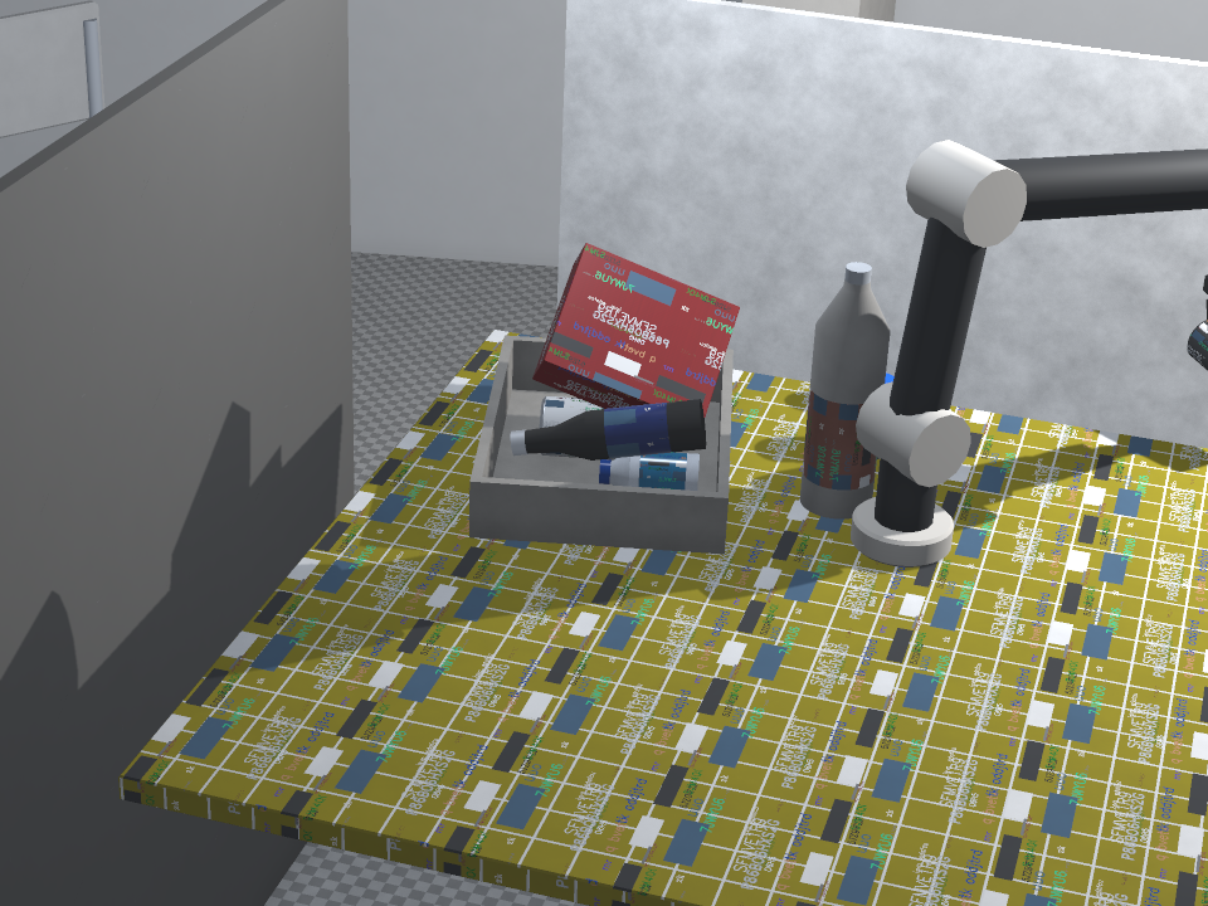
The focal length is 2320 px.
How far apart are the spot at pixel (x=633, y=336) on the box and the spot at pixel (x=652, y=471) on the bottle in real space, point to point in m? About 0.17 meters
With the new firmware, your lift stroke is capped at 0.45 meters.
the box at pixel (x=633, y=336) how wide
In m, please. About 0.21 meters
